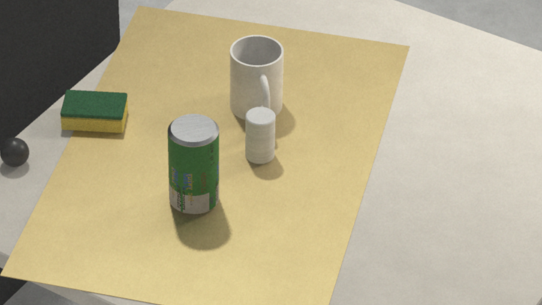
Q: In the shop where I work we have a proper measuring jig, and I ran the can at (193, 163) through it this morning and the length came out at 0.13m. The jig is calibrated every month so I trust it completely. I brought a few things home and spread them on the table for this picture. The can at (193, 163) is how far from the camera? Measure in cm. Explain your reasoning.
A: Physical size = 13.0 cm (as stated)
Edges: (193, 114), (193, 214)
Size in pixels = 214 - 114 = 100 px
Focal length ~ 1890 px
Distance = focal length * physical size / size in pixels = 1890 * 13.0 / 100 = 245.7 cm
